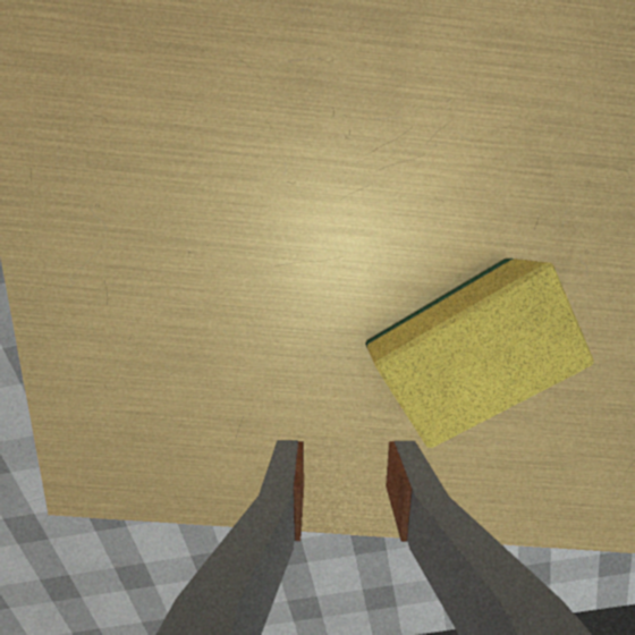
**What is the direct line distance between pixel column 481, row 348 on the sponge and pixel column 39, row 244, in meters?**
0.231 m.

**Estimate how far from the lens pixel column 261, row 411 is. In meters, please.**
0.185 m.

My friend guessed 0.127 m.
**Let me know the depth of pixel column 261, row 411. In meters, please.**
0.185 m.

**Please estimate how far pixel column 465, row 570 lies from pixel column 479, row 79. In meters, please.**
0.188 m.

